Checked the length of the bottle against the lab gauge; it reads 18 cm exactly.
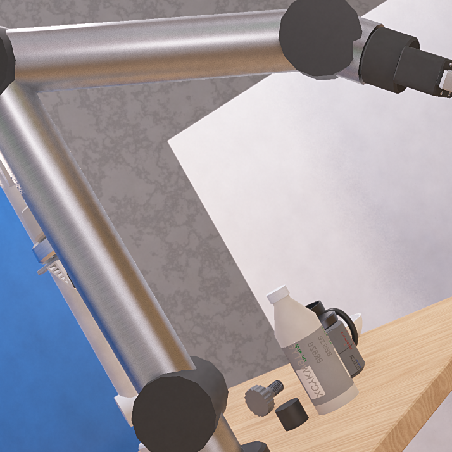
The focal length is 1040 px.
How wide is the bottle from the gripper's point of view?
6 cm
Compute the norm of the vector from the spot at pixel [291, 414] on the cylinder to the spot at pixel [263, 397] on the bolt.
17 cm
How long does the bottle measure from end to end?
18 cm
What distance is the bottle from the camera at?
138 cm
